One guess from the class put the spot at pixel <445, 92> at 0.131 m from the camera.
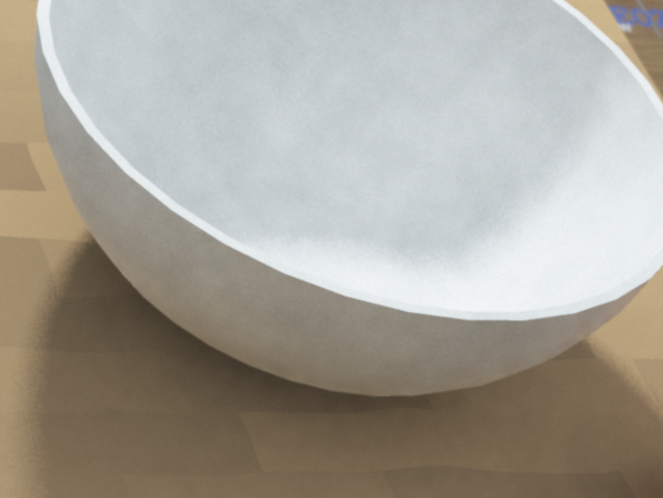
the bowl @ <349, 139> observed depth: 0.862 m
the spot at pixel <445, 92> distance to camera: 0.864 m
